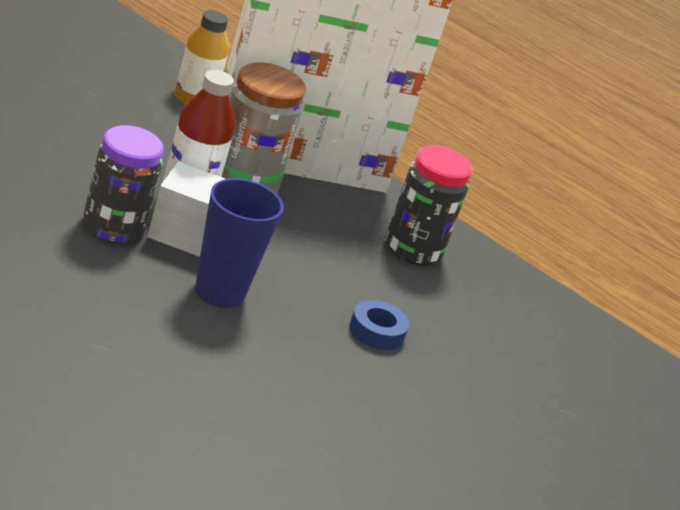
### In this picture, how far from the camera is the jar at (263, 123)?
1.79 meters

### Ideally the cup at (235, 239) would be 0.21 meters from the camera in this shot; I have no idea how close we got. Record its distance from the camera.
1.64 meters

